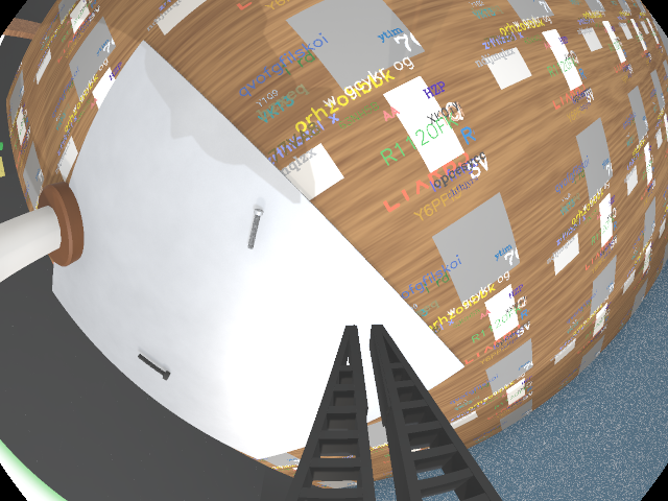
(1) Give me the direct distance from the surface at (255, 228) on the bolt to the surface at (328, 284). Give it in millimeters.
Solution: 63 millimeters.
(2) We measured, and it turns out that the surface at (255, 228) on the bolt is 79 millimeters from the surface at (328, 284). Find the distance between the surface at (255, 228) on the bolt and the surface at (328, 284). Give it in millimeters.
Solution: 79 millimeters.
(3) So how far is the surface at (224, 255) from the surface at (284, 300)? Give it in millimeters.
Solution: 68 millimeters.
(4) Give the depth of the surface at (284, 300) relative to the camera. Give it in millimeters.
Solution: 220 millimeters.
